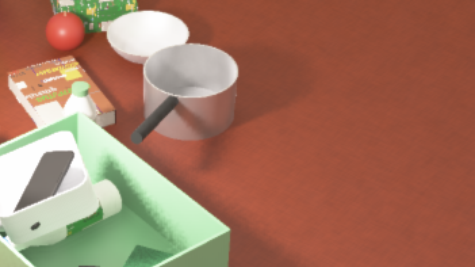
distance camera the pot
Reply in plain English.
The depth is 290 cm.
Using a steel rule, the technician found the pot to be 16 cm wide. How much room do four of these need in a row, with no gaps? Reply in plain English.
It works out to 64 cm.
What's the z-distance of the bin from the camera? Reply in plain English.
238 cm.
